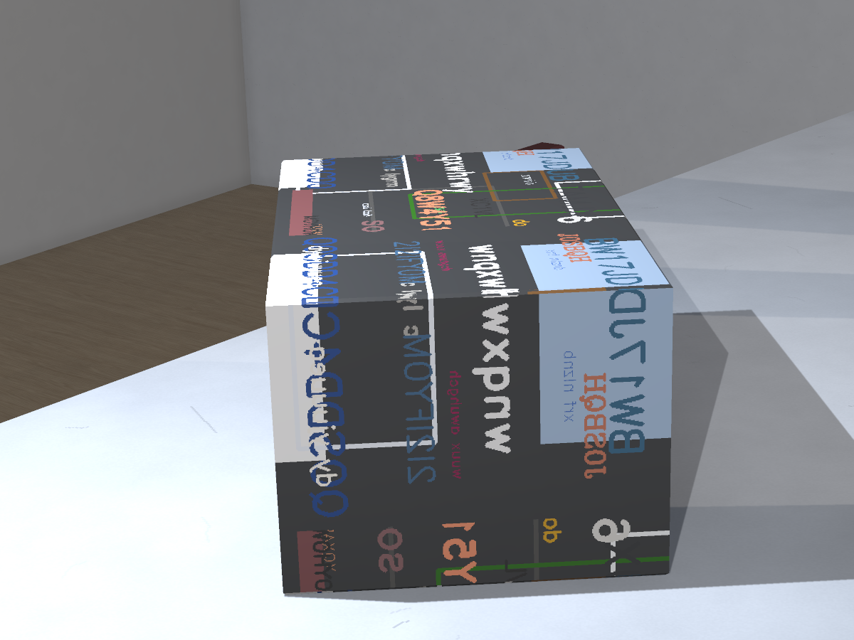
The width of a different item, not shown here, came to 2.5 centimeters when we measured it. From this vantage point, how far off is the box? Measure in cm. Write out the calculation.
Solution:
True size ≈ 9.4 cm
Endpoints: (269, 378), (672, 357)
Size in pixels = sqrt((672 - 269)^2 + (378 - 357)^2) = 404 px
Focal length ≈ 1720 px
Depth = focal length * true size / size in pixels = 1720 * 9.4 / 404 = 40.0 cm
